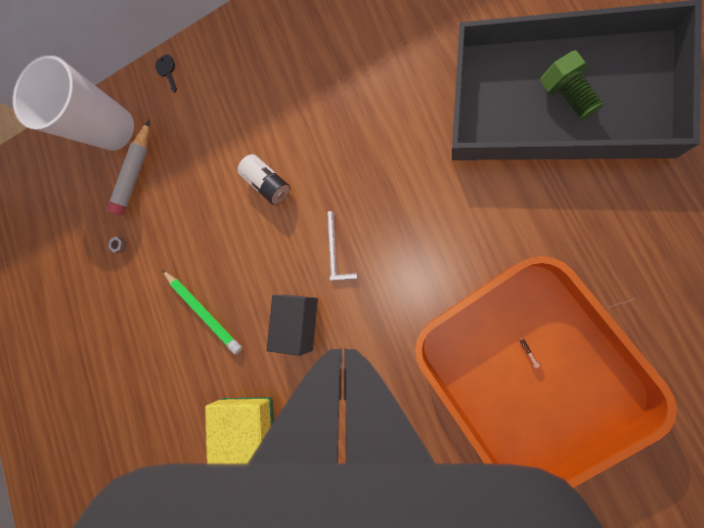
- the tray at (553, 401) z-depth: 0.32 m
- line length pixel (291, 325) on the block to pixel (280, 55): 0.29 m
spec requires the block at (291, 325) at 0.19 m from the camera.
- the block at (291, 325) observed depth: 0.35 m
